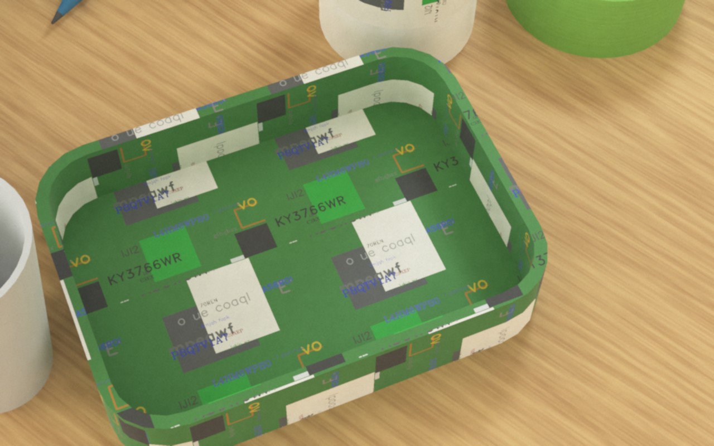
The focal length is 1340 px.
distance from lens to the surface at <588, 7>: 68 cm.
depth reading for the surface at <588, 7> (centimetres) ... 68
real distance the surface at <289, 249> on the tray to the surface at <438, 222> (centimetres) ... 7
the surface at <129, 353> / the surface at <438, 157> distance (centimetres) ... 18
